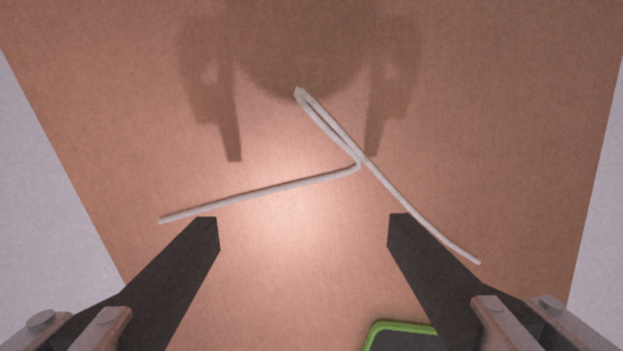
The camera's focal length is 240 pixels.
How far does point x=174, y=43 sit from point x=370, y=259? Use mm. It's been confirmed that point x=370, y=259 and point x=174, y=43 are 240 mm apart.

240

